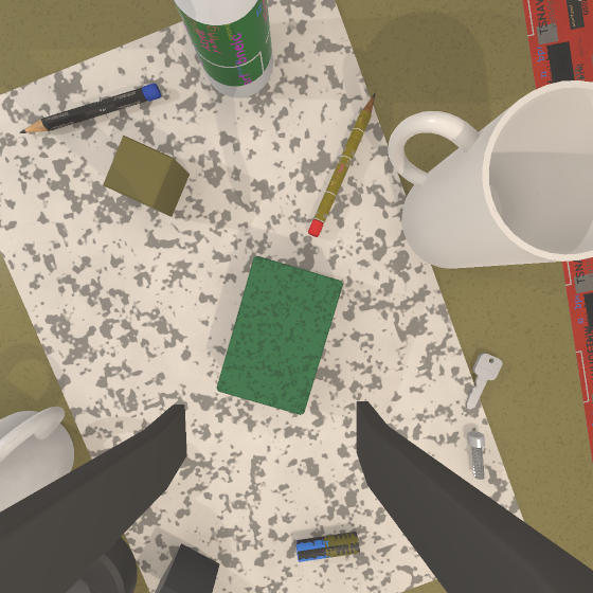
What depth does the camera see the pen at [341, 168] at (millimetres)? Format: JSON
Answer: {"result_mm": 242}
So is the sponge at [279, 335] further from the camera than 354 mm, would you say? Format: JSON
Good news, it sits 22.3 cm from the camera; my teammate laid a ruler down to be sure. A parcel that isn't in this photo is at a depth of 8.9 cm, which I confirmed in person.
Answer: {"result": false}
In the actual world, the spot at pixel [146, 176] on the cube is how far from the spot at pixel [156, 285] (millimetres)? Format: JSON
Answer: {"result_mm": 83}
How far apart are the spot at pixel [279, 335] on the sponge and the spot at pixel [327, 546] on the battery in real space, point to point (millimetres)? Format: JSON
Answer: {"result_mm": 179}
